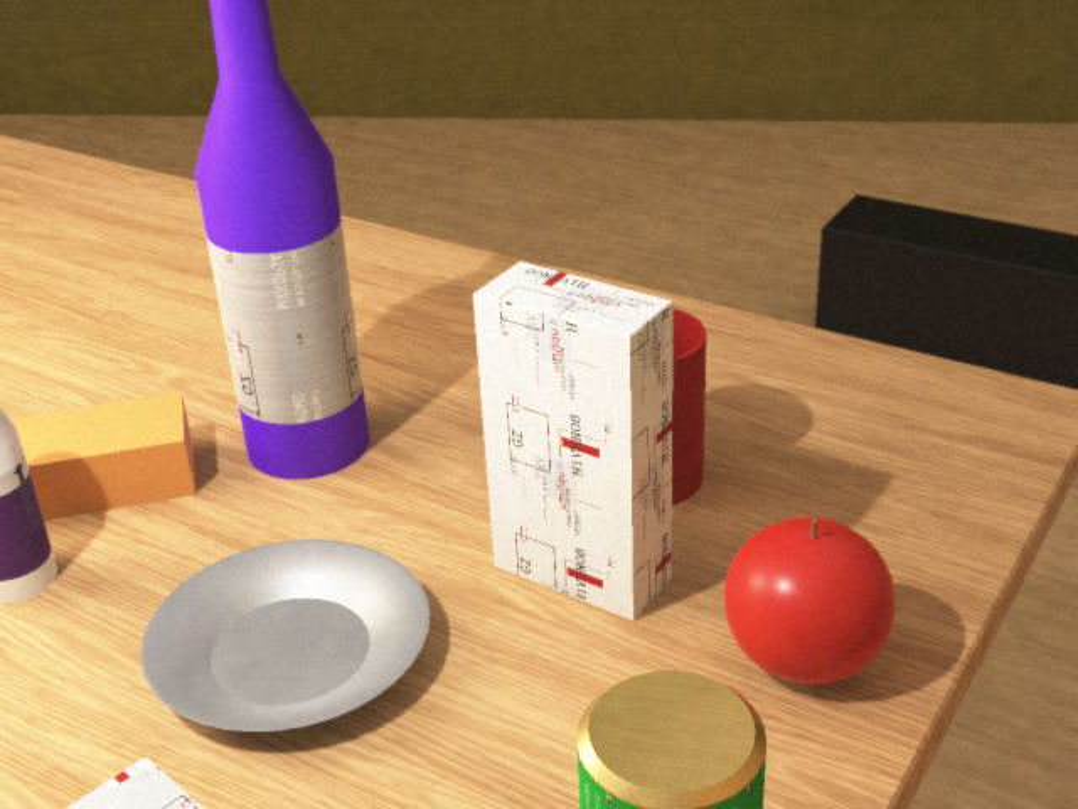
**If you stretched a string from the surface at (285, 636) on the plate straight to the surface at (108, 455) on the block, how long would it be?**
Roughly 173 mm

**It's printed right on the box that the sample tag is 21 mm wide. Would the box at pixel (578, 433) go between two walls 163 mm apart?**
Yes

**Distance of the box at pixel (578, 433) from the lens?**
Roughly 678 mm

